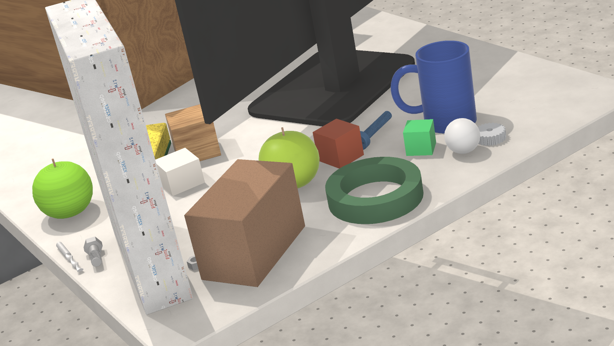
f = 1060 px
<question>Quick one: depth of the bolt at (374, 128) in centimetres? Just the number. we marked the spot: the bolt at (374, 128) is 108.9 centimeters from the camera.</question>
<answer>108.9</answer>
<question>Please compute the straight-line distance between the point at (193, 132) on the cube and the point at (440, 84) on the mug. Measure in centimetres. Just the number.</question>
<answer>25.9</answer>
